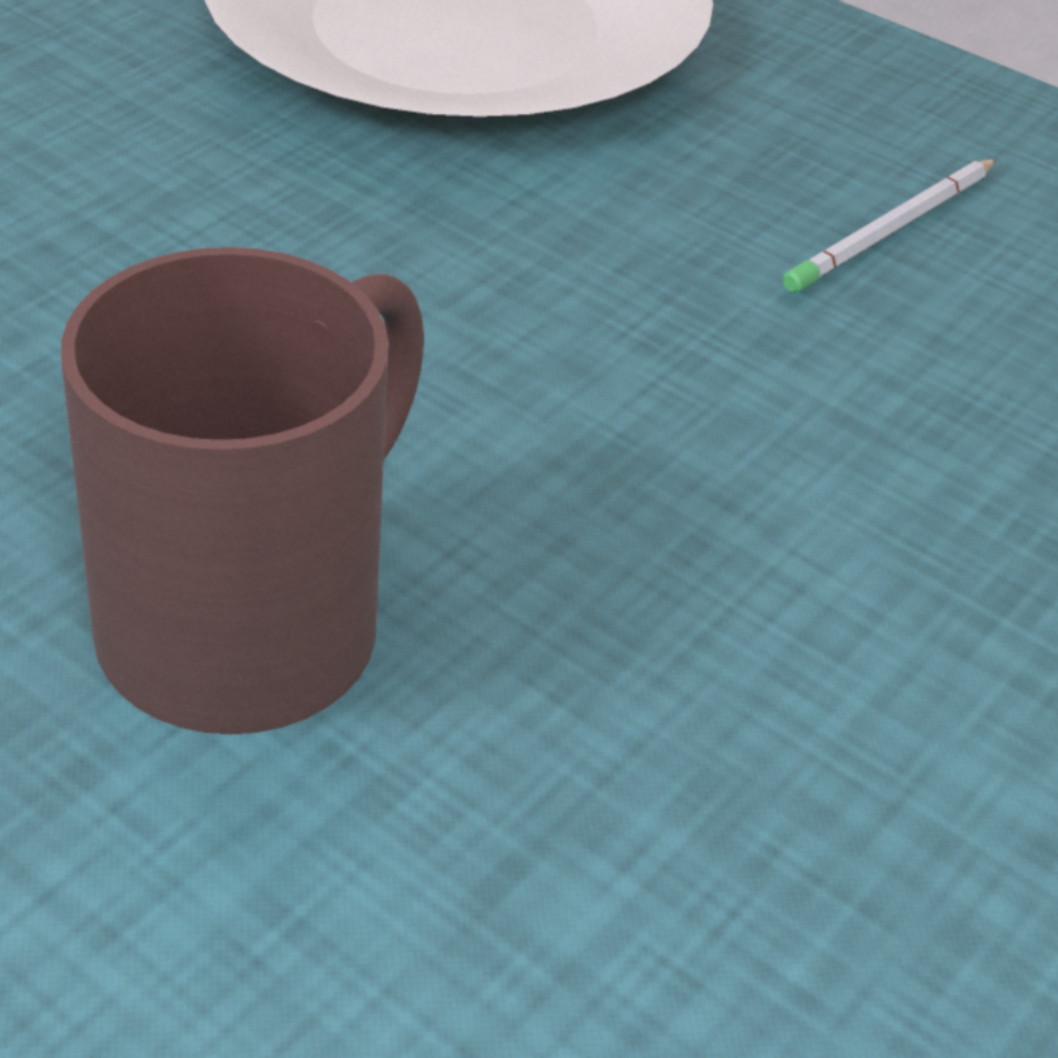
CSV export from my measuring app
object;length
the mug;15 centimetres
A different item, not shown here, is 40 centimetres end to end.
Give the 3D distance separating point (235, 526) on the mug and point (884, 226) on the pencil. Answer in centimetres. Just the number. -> 38.8
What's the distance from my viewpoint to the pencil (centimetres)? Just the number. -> 77.7
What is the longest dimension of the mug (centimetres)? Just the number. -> 15
